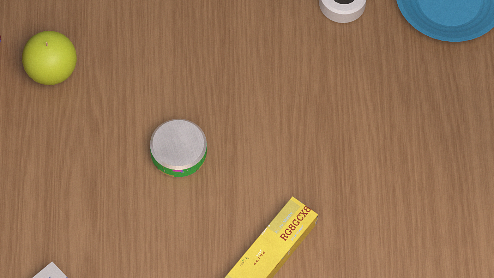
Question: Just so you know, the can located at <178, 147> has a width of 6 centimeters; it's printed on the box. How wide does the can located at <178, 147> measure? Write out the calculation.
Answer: True size = 6.0 cm (given)
Answer: 6.0 cm
